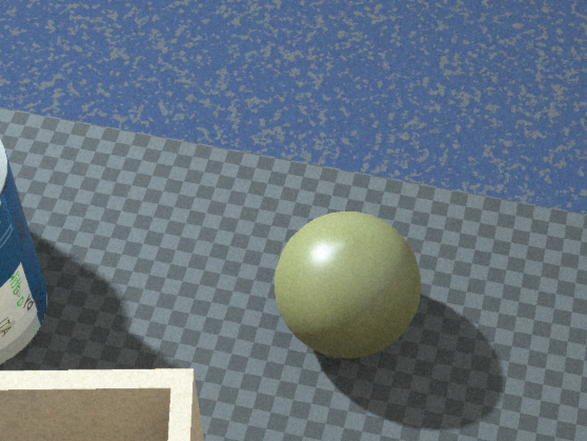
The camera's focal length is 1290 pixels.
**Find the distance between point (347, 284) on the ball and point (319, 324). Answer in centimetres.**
~2.3 cm

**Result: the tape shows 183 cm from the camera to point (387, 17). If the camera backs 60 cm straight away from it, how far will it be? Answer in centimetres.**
243 cm

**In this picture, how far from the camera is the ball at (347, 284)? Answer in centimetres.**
~55.5 cm

